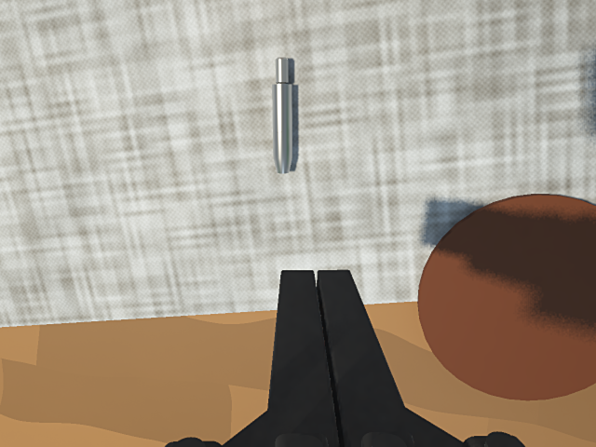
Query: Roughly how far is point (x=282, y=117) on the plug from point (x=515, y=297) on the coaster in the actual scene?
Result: 13.3 cm.
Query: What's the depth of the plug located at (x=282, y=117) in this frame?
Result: 19.6 cm.
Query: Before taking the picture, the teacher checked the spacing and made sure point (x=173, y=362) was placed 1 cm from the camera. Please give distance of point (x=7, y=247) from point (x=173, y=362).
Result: 10.7 cm.
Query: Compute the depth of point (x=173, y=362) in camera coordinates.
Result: It looks closer to 24.7 cm, so I'd double-check that 1 cm.
